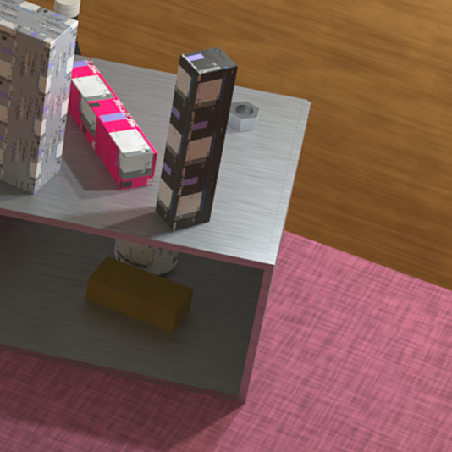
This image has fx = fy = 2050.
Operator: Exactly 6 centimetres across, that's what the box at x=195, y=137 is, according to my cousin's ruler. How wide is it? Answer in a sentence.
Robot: The physical width of the box at x=195, y=137 comes out to 6 centimetres.
